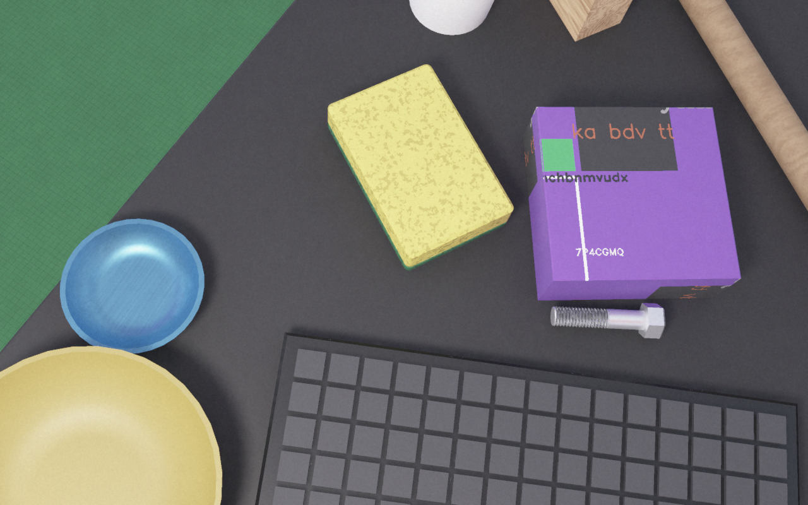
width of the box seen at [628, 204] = 11.7 cm.
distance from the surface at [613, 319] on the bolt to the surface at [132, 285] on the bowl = 28.3 cm.
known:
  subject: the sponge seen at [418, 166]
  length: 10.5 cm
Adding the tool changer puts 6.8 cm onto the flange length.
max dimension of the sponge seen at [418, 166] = 10.5 cm.
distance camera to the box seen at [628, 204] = 49.3 cm.
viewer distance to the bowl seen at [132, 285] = 49.2 cm.
